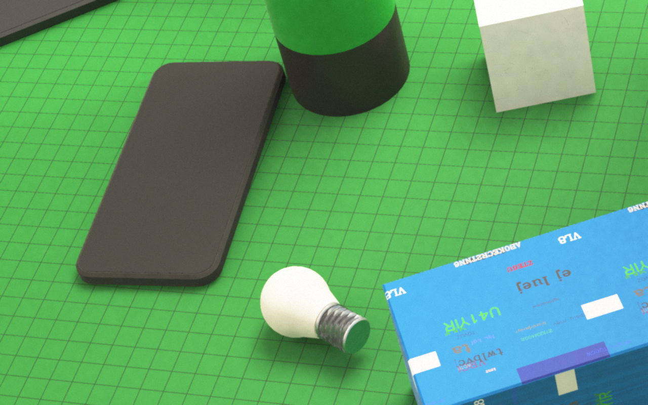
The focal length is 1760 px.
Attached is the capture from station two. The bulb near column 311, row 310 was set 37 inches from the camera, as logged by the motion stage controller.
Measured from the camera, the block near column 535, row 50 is 40.5 inches away.
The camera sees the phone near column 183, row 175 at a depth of 42 inches.
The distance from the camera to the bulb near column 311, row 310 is 37 inches.
